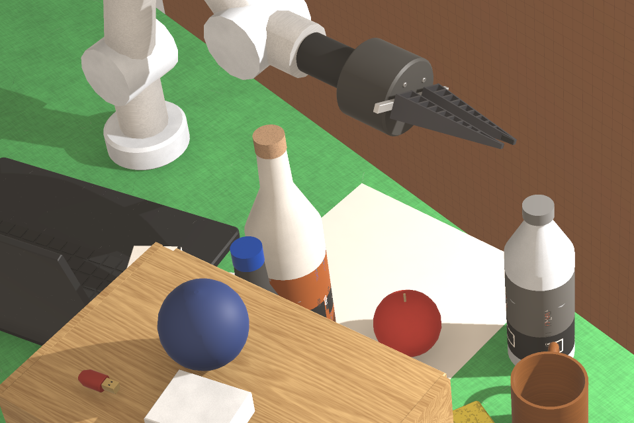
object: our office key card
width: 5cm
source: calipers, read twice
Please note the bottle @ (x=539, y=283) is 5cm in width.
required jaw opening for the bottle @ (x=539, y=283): 5cm
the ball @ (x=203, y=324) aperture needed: 5cm
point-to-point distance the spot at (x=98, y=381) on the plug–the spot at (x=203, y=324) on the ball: 8cm
